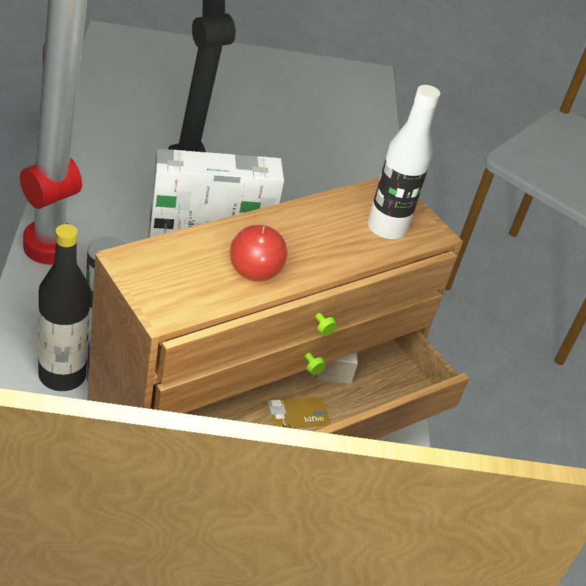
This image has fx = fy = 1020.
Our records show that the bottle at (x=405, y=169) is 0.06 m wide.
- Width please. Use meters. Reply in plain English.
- 0.06 m, going by the figure you gave.
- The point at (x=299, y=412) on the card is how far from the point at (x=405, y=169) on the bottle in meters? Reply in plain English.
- It comes to 0.41 m.
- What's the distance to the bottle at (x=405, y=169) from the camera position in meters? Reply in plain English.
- The camera is 1.44 m from the bottle at (x=405, y=169).
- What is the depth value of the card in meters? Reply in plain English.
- Depth: 1.57 m.
